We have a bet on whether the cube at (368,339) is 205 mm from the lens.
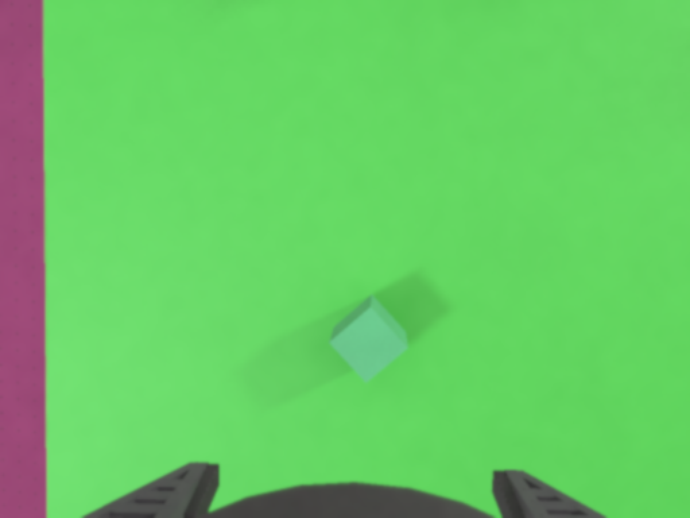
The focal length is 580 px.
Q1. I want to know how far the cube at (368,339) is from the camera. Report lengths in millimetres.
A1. 227 mm

